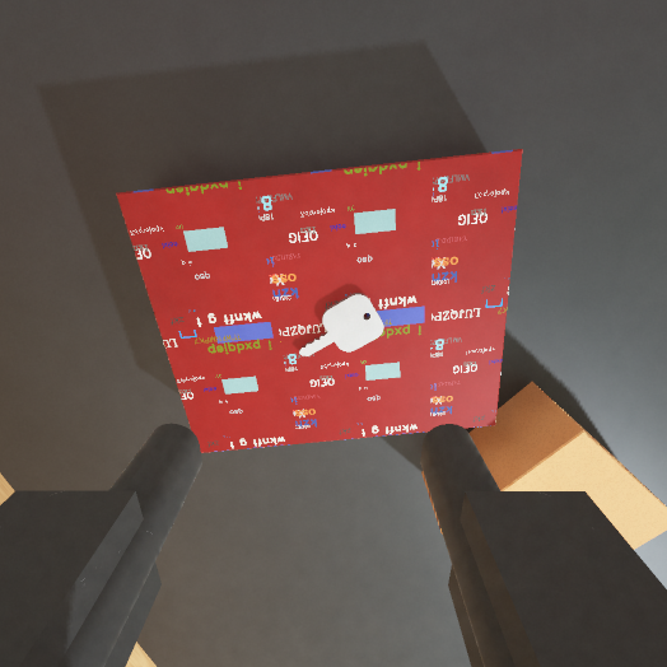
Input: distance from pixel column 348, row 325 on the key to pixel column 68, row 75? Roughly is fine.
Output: 19 centimeters
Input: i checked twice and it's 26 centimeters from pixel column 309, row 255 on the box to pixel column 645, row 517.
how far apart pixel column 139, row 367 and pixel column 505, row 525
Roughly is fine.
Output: 23 centimeters
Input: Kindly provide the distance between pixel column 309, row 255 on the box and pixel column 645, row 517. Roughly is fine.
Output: 26 centimeters
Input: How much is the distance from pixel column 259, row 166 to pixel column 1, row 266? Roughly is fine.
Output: 16 centimeters
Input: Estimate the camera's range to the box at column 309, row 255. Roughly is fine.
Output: 17 centimeters
